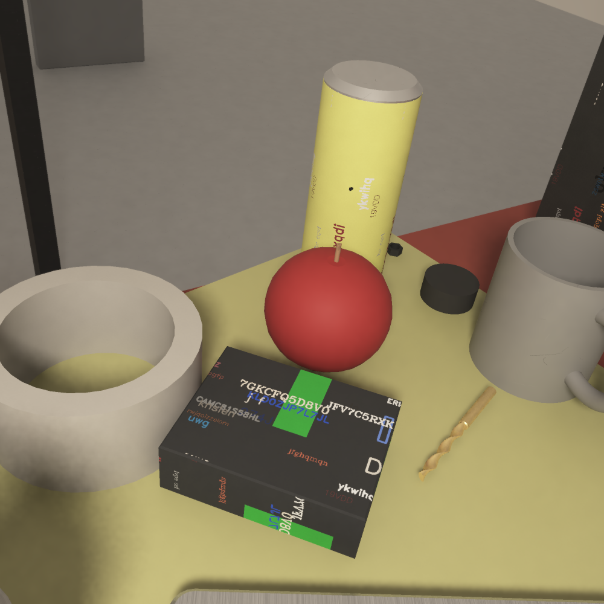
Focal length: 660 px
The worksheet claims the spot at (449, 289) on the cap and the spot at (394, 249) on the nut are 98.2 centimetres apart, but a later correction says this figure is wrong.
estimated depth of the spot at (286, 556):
26.9 centimetres
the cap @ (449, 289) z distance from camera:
40.6 centimetres
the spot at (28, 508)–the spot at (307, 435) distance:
12 centimetres
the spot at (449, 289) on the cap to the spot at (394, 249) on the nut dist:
6.1 centimetres
